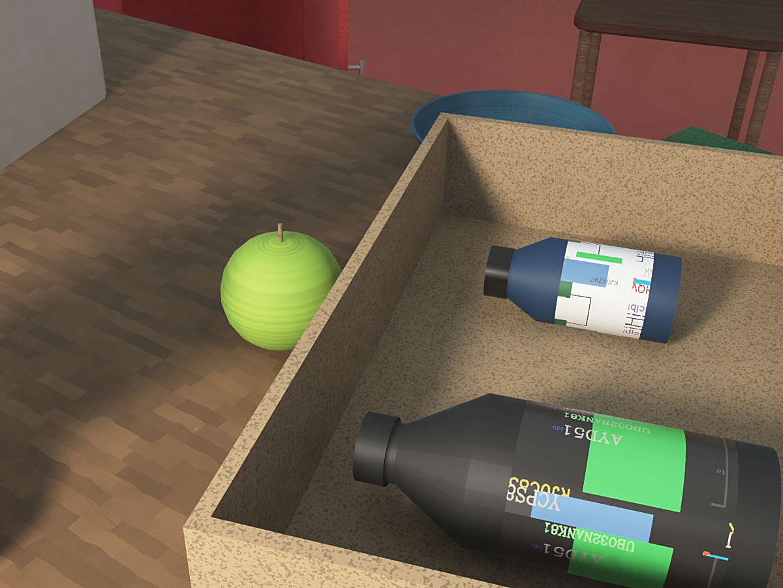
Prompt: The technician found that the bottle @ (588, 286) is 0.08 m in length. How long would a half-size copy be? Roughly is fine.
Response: 0.04 m

